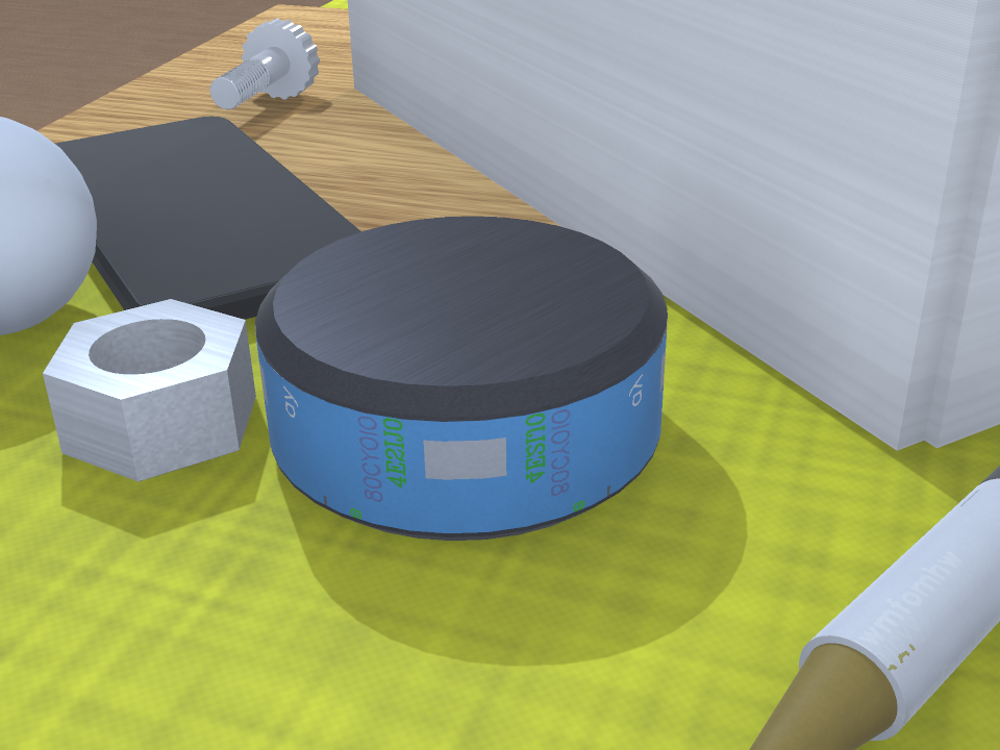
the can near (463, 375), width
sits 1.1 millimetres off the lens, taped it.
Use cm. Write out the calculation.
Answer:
1.1 millimetres can't be right, so I'll go by the picture.
Depth: about 24.0 cm
Endpoints: (261, 378), (664, 378)
Apparent size = 664 - 261 = 403 px
Focal length: about 1220 px
Real size = depth * apparent size / focal length = 24.0 * 403 / 1220 = 7.9 cm
